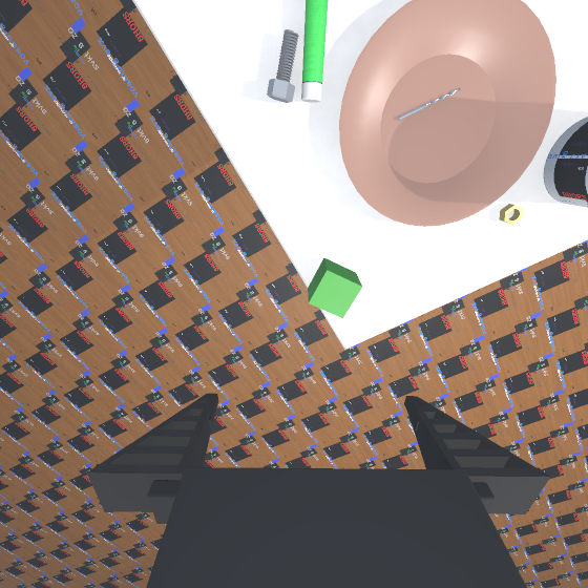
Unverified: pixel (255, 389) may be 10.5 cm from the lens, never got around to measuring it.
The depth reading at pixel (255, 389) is 117.7 cm.
